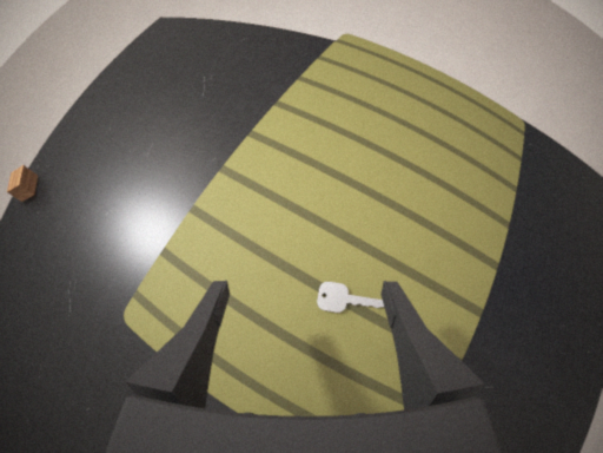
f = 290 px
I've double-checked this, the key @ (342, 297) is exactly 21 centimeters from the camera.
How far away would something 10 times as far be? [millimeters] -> 2100 mm
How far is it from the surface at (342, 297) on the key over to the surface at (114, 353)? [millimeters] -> approx. 202 mm
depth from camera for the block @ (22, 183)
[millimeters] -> approx. 238 mm
